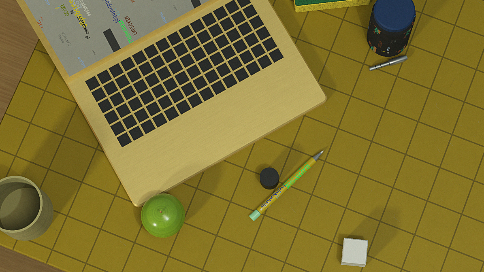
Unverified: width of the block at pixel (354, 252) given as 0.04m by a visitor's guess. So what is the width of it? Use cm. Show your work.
Depth ≈ 172.6 cm
Edge pixels: (342, 251), (366, 253)
Size in the image = √((366 − 342)² + (253 − 251)²) = 24 px
Focal length ≈ 1270 px
Actual size = depth × size in the image / focal length = 172.6 × 24 / 1270 = 3.3 cm
